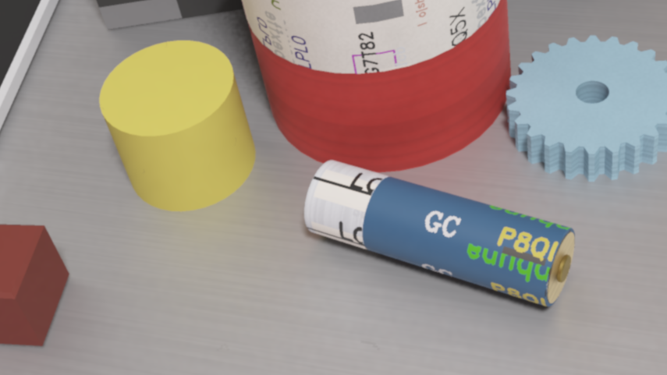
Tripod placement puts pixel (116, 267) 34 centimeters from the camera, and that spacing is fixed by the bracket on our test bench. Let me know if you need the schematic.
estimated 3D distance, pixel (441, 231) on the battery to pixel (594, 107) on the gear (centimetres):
7
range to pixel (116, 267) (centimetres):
34
